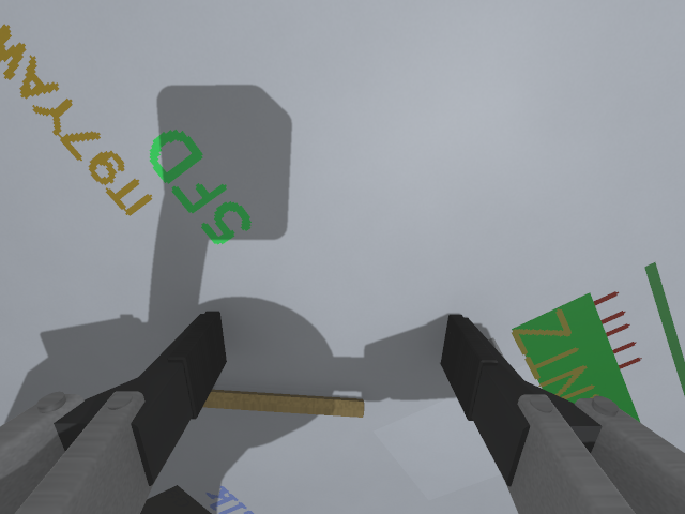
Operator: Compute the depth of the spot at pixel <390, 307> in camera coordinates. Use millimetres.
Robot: 108
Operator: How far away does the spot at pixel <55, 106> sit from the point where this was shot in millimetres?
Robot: 87
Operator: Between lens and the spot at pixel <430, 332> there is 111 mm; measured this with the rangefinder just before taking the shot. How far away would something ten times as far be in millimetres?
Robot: 1110
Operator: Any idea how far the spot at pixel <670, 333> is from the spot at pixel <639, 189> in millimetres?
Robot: 61
